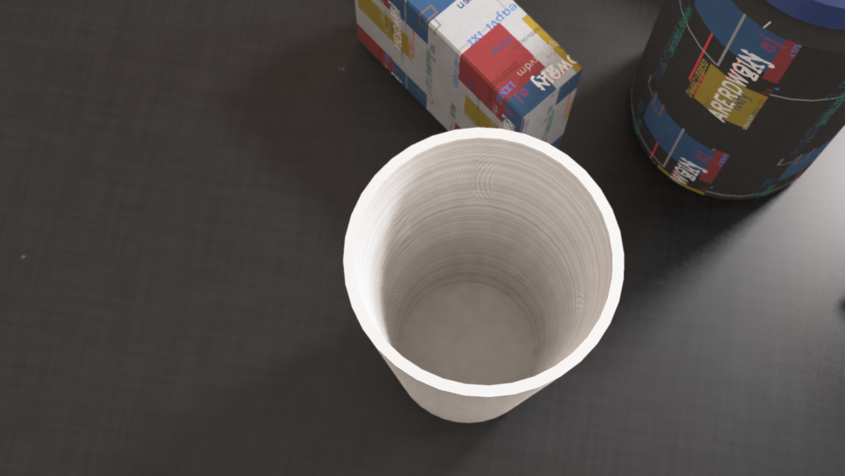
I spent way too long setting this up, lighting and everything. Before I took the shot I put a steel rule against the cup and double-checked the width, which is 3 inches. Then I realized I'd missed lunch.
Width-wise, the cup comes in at 3 inches.
